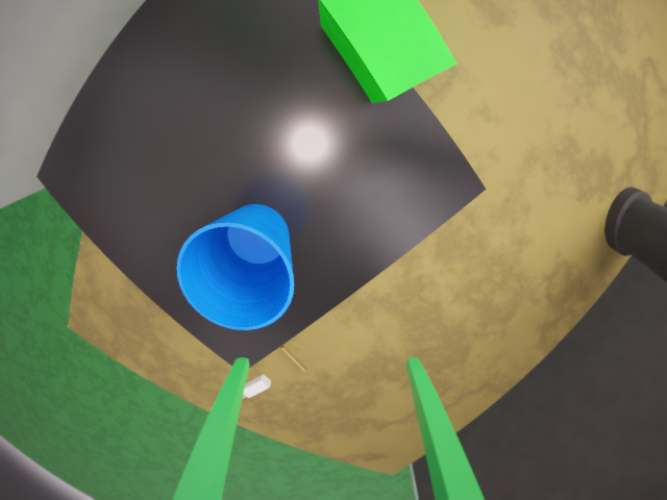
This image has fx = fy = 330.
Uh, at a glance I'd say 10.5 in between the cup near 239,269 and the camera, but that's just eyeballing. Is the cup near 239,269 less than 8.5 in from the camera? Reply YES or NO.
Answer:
NO
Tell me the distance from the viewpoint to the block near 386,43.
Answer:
7 in
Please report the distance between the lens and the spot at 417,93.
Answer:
10.4 in
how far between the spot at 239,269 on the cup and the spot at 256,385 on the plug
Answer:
6.9 in
